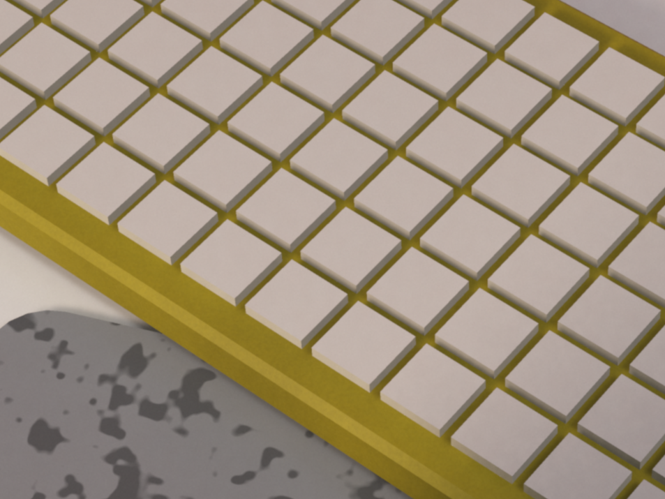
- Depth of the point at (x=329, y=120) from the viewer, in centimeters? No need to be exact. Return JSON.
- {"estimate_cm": 57}
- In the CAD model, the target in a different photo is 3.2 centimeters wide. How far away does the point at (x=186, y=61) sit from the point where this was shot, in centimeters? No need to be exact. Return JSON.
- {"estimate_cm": 58}
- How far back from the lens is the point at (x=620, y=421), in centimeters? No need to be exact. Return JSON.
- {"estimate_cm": 51}
